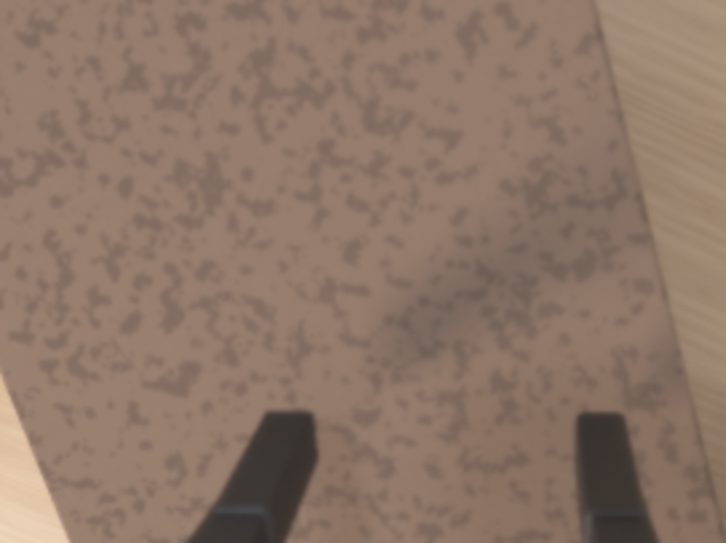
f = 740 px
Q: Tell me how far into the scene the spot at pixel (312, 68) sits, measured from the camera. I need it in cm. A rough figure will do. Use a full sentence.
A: The spot at pixel (312, 68) sits 10 cm from the camera.
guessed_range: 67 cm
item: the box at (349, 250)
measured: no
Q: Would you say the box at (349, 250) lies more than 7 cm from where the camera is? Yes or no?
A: Yes
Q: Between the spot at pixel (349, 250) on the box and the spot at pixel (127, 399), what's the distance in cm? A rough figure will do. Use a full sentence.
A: As the crow flies, the spot at pixel (349, 250) on the box to the spot at pixel (127, 399) is 4 cm.
